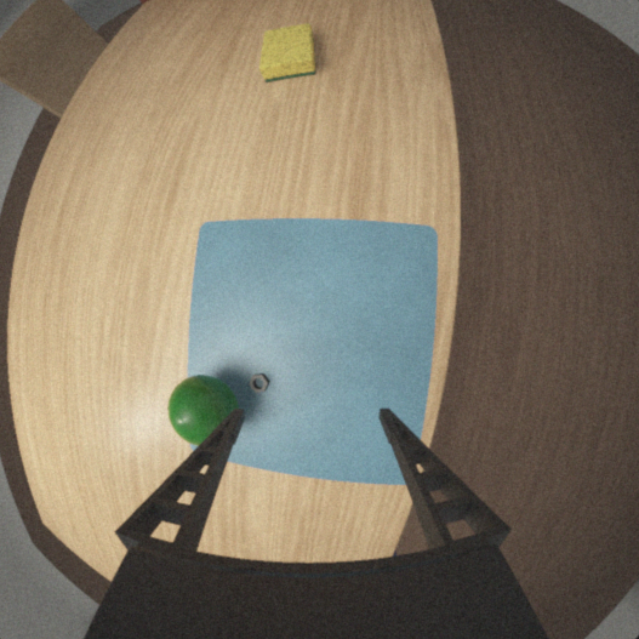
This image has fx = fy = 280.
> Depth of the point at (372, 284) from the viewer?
24.6 cm
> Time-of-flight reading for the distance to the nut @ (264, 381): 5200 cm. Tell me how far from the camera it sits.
It looks closer to 25 cm, so I'd double-check that 5200 cm.
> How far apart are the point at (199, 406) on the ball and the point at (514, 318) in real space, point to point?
129.1 cm
